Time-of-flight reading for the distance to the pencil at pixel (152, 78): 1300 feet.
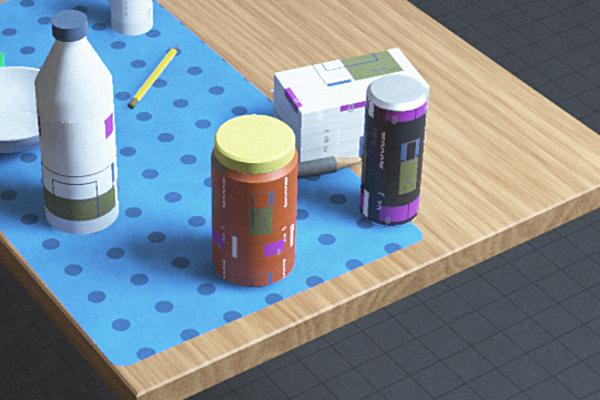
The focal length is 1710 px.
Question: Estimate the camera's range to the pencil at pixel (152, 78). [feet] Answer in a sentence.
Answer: That 1300 feet doesn't fit this picture. I'd estimate 5.6 feet.

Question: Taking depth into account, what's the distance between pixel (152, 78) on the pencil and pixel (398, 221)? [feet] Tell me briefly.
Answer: Close to 1.1 feet.

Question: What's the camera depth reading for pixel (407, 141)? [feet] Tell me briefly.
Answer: 4.8 feet or so.

